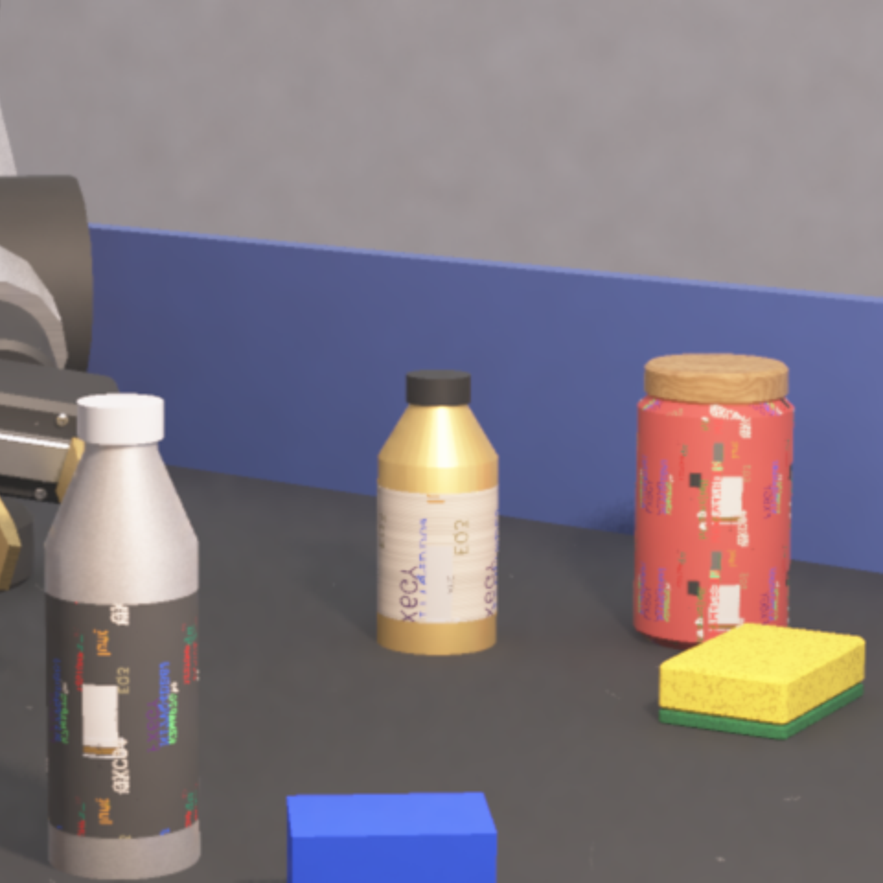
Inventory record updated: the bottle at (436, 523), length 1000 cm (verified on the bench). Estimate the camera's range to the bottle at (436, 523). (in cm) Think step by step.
1000 cm can't be right, so I'll go by the picture.
Actual span ≈ 13.1 cm
Endpoints: (437, 370), (437, 653)
Span in the image = 653 − 370 = 283 px
Focal length ≈ 3200 px
Distance from the camera = focal length × actual span ÷ span in the image = 3200 × 13.1 ÷ 283 = 148.1 cm
